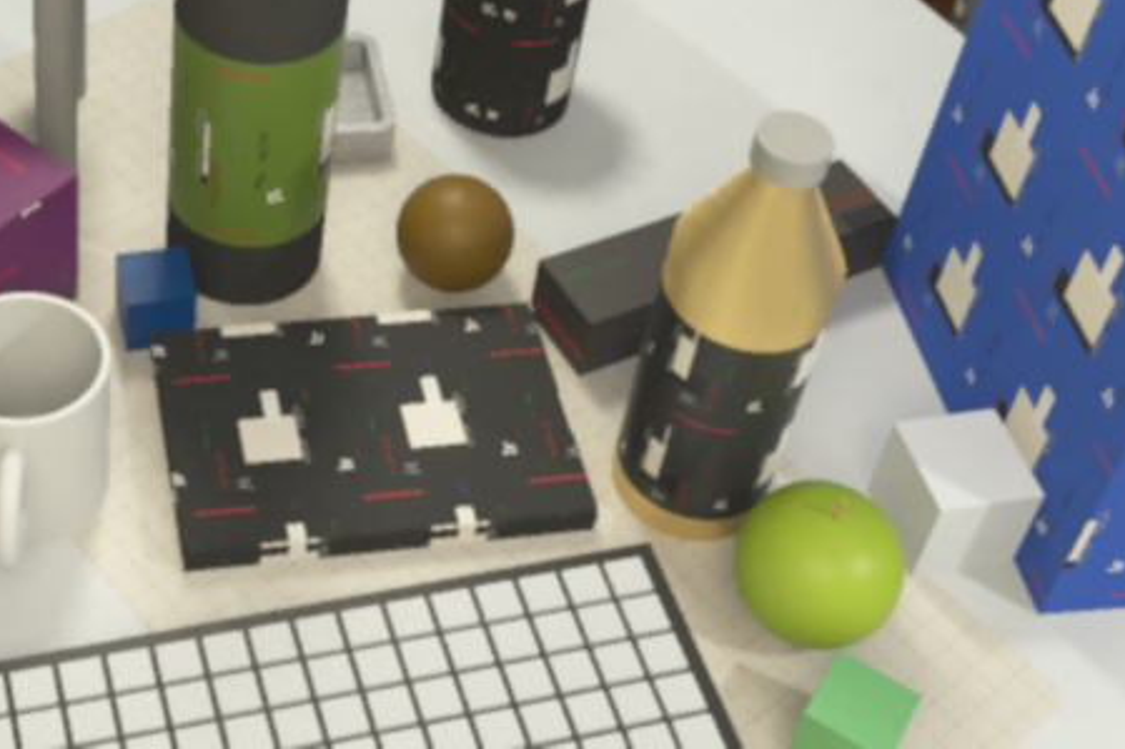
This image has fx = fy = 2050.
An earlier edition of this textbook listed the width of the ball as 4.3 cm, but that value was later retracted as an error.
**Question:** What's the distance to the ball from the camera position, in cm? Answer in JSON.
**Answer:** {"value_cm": 94.4}

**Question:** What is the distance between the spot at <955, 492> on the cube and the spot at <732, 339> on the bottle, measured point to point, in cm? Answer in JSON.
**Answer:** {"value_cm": 13.7}

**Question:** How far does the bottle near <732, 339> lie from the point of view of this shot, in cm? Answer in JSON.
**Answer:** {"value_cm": 80.1}

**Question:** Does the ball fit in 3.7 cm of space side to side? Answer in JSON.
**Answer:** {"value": false}

